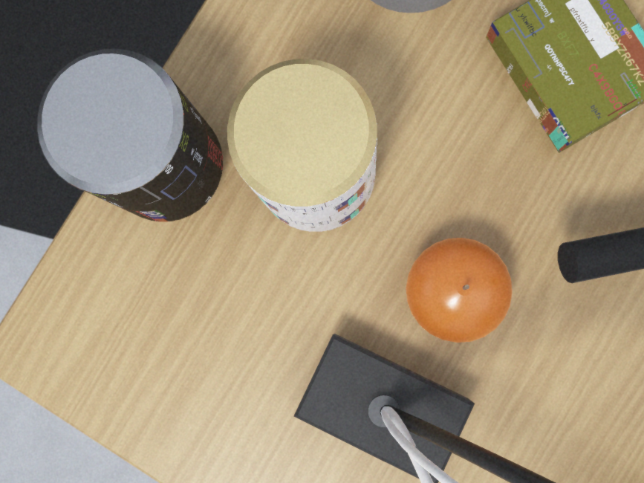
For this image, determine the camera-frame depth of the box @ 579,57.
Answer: 44.3 centimetres
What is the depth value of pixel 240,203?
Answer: 47.3 centimetres
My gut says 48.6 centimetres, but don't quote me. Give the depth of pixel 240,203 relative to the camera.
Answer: 47.3 centimetres
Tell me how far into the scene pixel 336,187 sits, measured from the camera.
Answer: 35.9 centimetres
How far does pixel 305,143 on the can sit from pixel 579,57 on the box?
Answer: 19.1 centimetres
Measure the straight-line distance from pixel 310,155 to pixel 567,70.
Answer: 18.3 centimetres
